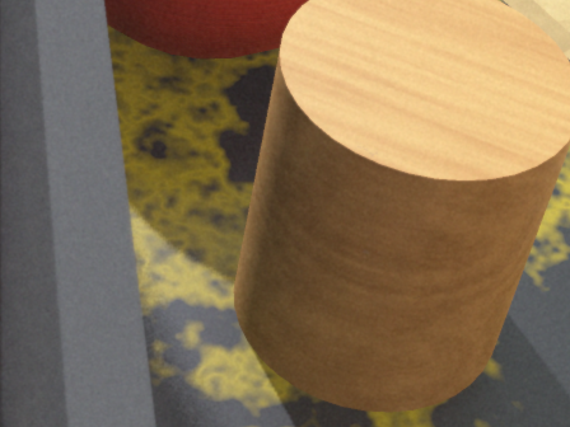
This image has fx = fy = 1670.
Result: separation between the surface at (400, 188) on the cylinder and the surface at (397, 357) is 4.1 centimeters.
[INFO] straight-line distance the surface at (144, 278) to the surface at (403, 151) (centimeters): 7.3
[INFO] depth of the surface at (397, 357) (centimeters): 29.2
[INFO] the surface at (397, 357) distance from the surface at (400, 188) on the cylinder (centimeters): 4.1
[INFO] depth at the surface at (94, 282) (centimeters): 15.5
